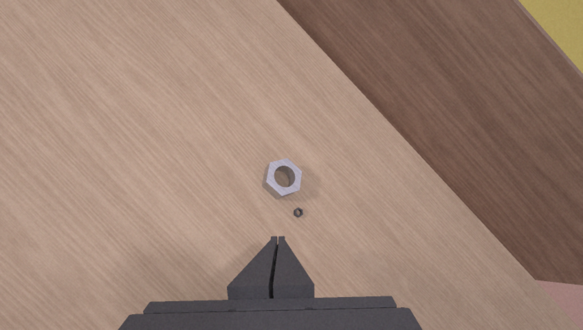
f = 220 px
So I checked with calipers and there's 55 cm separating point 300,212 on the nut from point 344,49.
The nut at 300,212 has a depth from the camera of 32.1 cm.
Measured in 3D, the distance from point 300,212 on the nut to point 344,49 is 55 cm.
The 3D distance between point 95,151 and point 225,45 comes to 24.5 cm.
